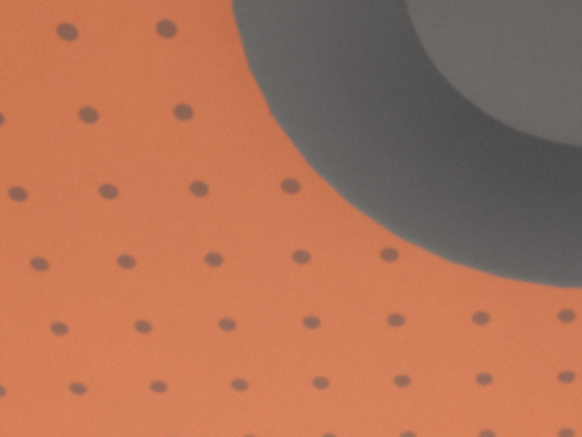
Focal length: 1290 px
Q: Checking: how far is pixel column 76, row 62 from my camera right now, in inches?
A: Around 14 in.
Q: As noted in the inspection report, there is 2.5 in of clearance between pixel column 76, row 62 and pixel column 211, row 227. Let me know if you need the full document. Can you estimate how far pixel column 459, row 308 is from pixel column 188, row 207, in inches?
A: It comes to 3.4 in.
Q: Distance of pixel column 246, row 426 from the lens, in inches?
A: The camera is 17.2 in from pixel column 246, row 426.
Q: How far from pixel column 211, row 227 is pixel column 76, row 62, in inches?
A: Using the given value, 2.5 in.
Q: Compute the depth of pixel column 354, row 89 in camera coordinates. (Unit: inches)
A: 13.2 in from the camera.
